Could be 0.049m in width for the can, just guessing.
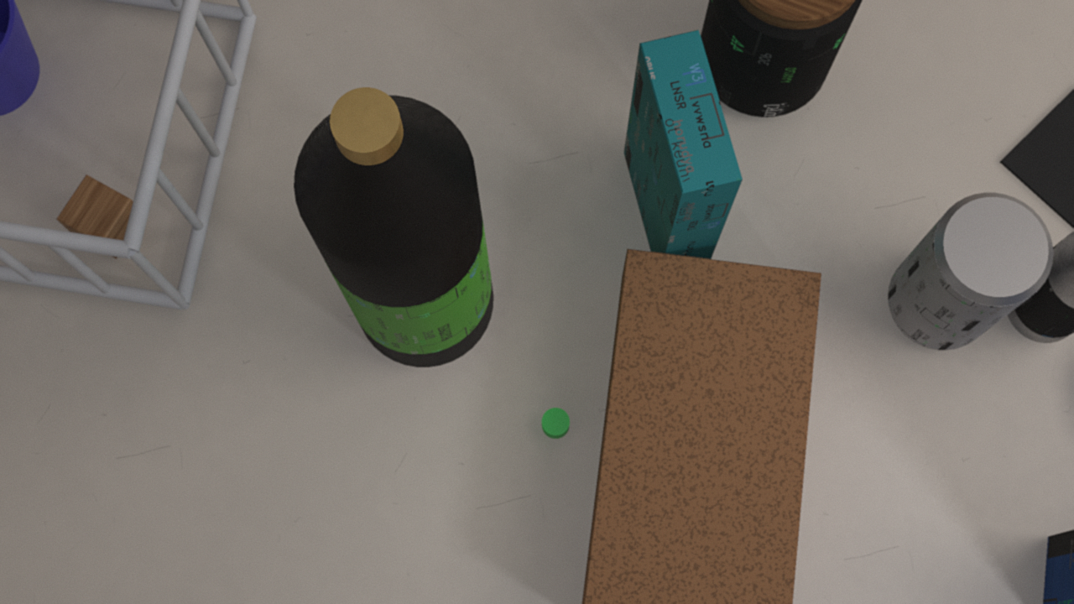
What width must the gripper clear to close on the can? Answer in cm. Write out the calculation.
Depth ≈ 80.3 cm
Endpoints: (929, 232), (1009, 312)
Size in pixels = √((1009 − 929)² + (312 − 232)²) = 113 px
Focal length ≈ 1440 px
Real size = depth × size in pixels ÷ focal length = 80.3 × 113 ÷ 1440 = 6.3 cm
